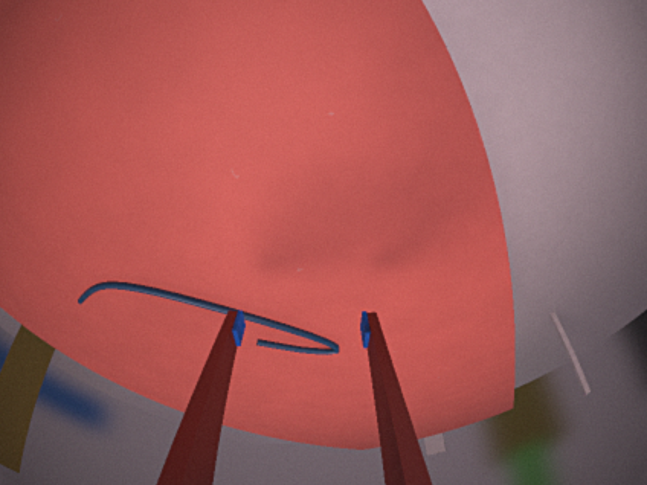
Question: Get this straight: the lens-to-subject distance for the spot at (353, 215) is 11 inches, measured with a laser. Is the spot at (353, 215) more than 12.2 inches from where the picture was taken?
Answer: nope

